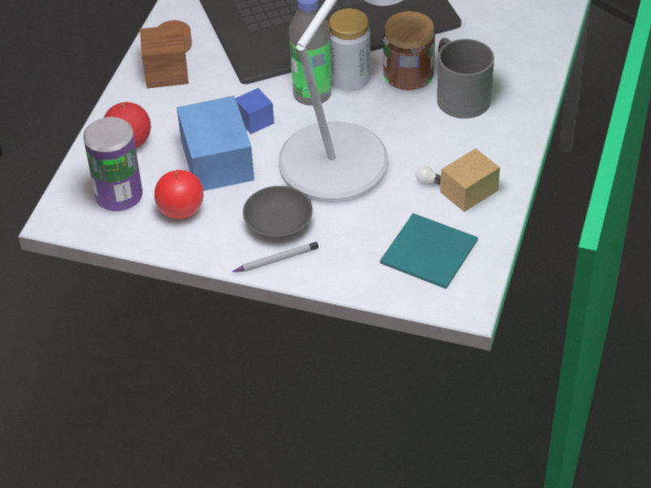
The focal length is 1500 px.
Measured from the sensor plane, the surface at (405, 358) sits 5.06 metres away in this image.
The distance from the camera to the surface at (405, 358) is 5.06 metres.
